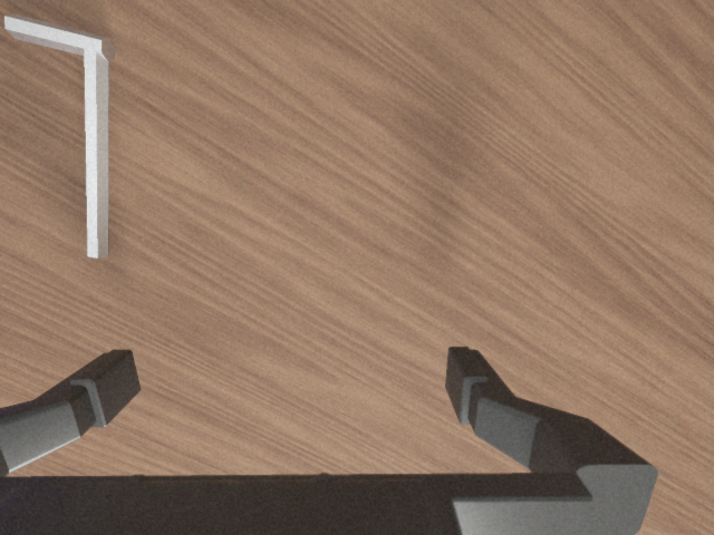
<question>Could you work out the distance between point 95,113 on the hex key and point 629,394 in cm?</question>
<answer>Around 23.2 centimeters.</answer>
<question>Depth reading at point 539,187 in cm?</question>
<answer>Around 11.8 centimeters.</answer>
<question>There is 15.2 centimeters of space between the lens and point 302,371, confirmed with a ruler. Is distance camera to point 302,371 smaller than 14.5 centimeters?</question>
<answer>No.</answer>
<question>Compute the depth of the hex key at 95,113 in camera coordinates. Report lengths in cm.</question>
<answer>Around 11.2 centimeters.</answer>
